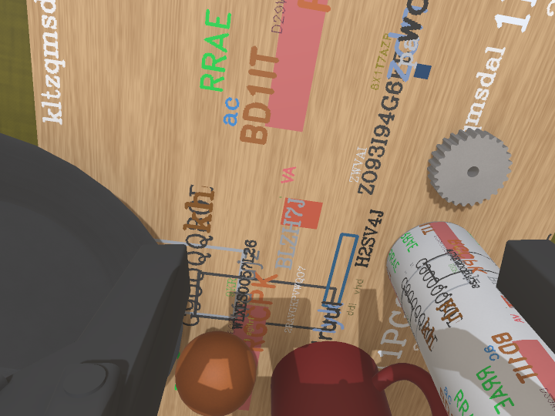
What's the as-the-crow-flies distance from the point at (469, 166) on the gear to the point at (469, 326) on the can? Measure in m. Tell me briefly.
roughly 0.086 m
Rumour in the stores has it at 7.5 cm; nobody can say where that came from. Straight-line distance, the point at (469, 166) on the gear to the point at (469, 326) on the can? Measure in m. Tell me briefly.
About 0.086 m.
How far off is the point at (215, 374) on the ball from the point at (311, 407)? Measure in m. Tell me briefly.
Straight line: 0.057 m.
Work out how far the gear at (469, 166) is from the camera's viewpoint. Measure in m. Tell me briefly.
About 0.224 m from the camera.
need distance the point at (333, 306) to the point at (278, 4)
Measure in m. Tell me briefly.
It comes to 0.176 m.
